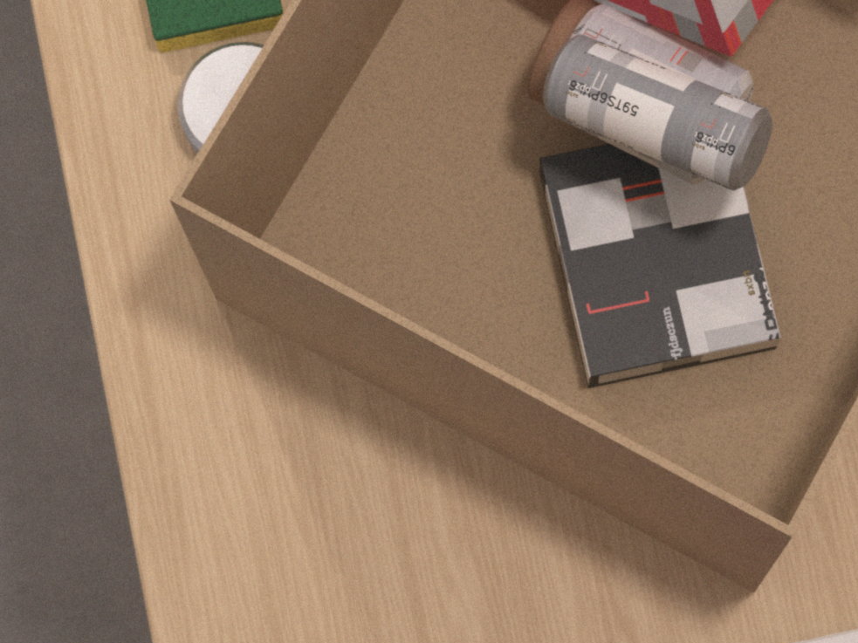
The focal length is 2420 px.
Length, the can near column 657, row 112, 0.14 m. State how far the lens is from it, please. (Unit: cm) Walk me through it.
Physical size = 14.0 cm, as given
Opposite edges: (549, 68), (763, 155)
Size in the image = √((763 - 549)² + (155 - 68)²) = 231 px
Depth = focal length · physical size / size in the image = 2420 · 14.0 / 231 = 146.7 cm
